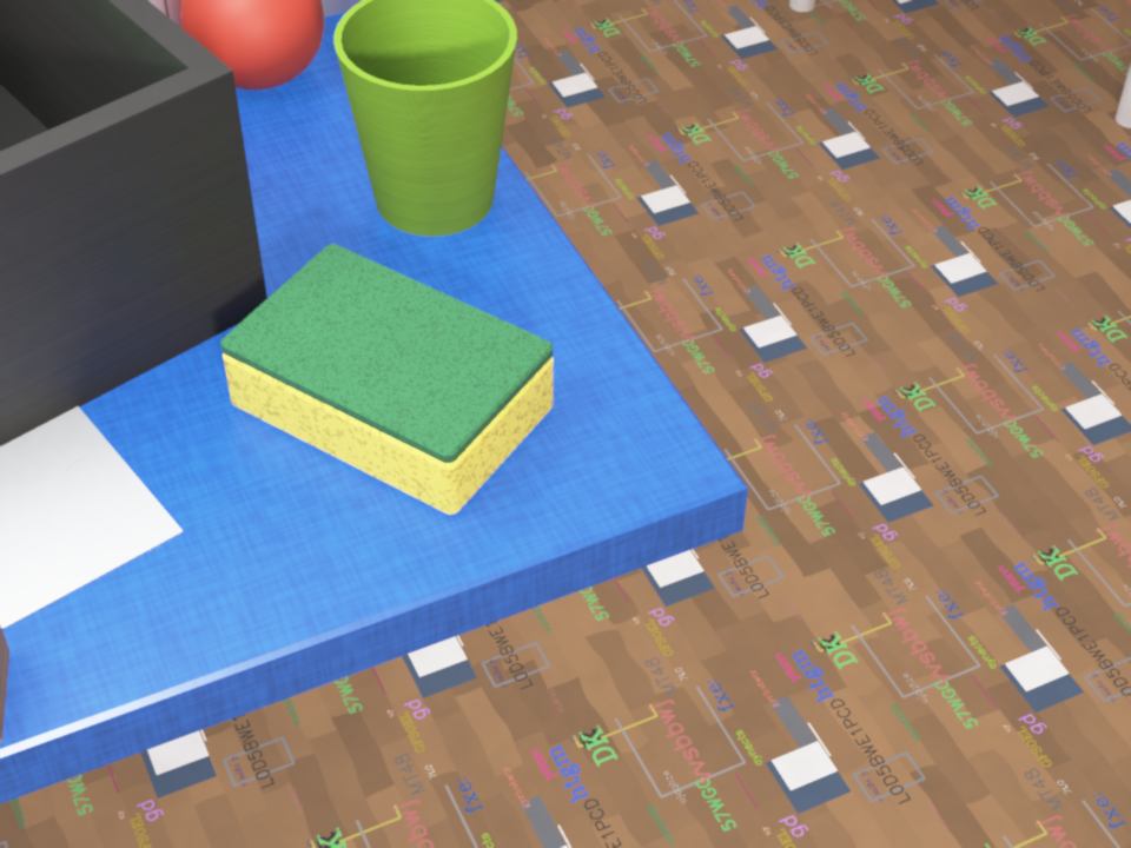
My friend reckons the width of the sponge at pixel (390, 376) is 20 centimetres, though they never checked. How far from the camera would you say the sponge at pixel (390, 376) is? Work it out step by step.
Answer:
Actual span ≈ 7.8 cm
Edge pixels: (343, 459), (430, 287)
Span in pixels = √((430 - 343)² + (459 - 287)²) = 193 px
Focal length ≈ 1810 px
Depth = focal length × actual span / span in pixels = 1810 × 7.8 / 193 = 73.2 cm
